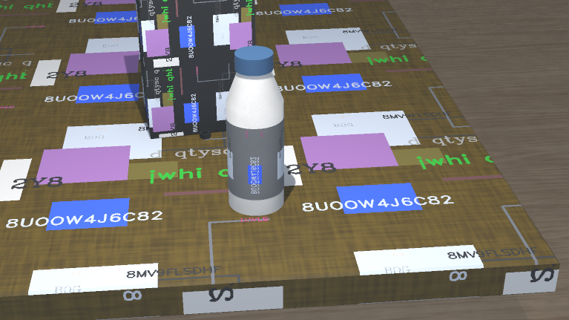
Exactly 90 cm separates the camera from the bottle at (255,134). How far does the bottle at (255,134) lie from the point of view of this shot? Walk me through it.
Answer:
Distance = 90.0 cm (your figure)
So the depth is 90.0 cm.
